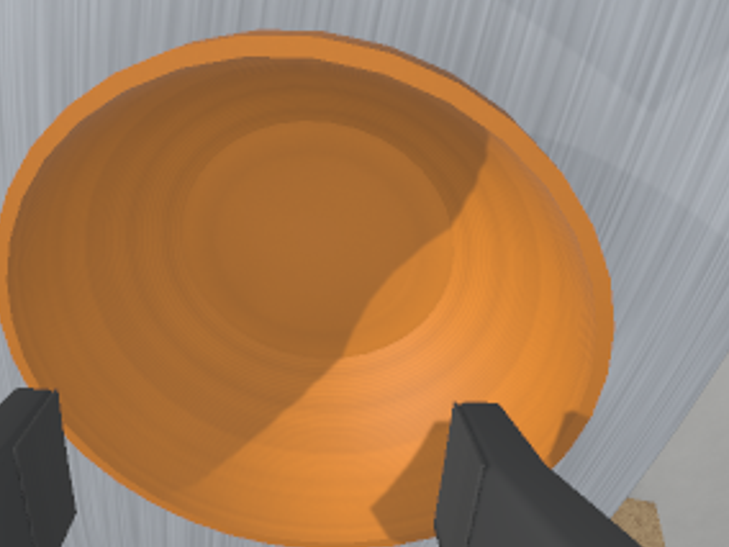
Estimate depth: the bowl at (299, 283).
15.1 centimeters
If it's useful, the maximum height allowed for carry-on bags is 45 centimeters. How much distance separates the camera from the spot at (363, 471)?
15.2 centimeters
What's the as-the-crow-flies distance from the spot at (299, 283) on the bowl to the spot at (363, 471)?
4.7 centimeters
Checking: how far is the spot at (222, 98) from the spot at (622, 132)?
7.9 centimeters
